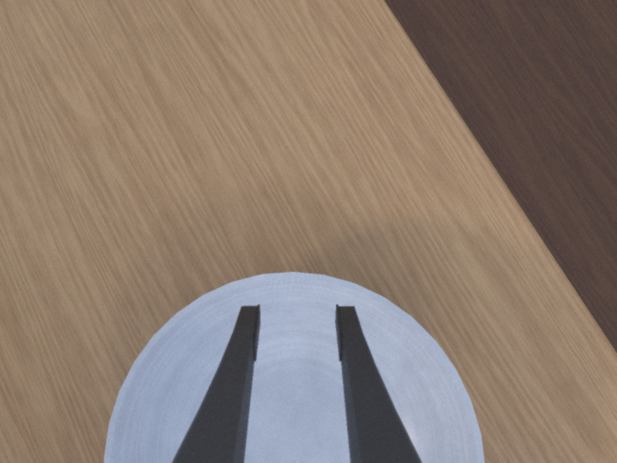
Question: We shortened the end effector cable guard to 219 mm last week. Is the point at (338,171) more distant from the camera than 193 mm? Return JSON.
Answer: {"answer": true}

